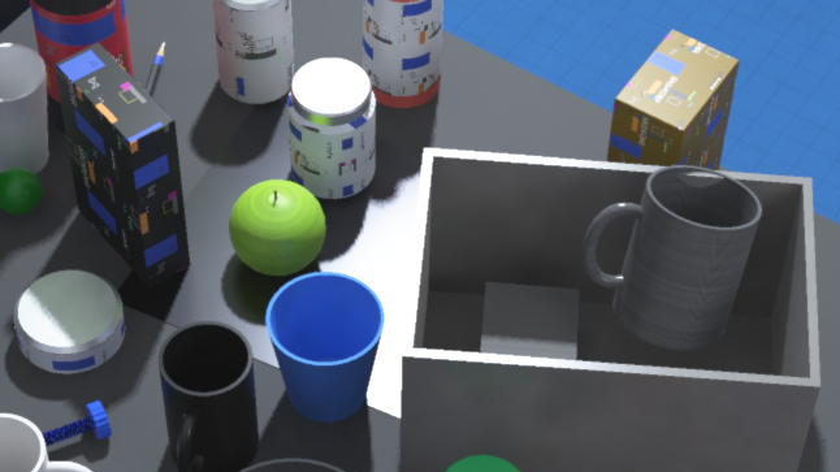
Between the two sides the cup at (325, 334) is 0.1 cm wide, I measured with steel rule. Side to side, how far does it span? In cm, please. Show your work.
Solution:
0.1 cm can't be right, so I'll go by the picture.
Distance ≈ 163.6 cm
Edges: (277, 361), (382, 328)
Apparent span = √((382 - 277)² + (361 - 328)²) = 110 px
Focal length ≈ 2130 px
Physical span = distance · apparent span / focal length = 163.6 · 110 / 2130 = 8.4 cm
